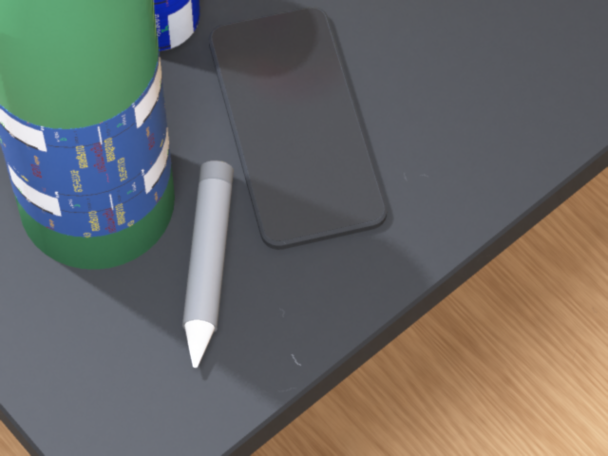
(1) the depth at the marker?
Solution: approx. 1.04 m
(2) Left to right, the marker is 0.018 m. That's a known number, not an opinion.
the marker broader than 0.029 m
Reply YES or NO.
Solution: NO
